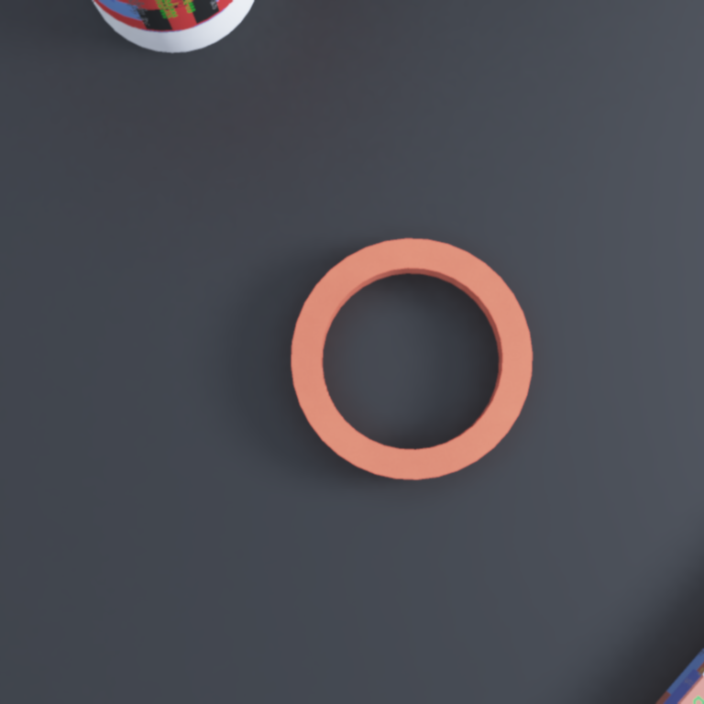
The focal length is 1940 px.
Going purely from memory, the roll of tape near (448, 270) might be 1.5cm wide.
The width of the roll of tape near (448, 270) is 10cm.
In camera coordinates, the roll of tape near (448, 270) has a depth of 81.1cm.
